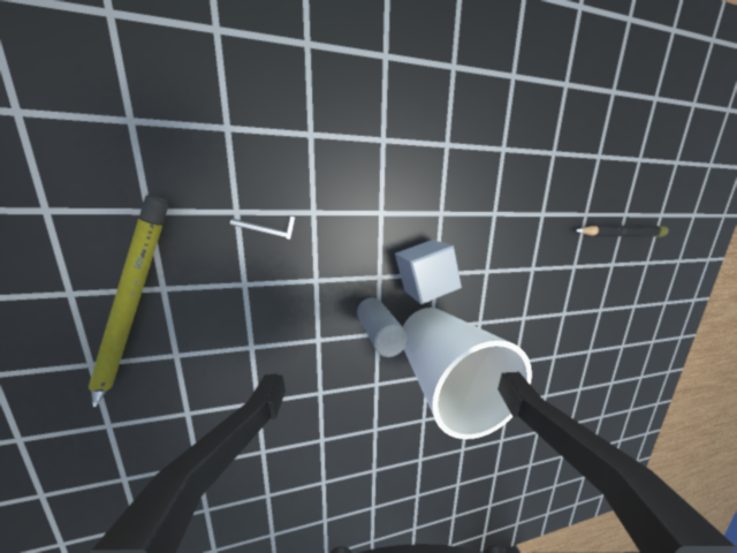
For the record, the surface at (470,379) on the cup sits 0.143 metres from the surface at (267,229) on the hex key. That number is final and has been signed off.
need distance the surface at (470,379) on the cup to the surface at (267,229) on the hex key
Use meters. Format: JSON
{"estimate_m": 0.143}
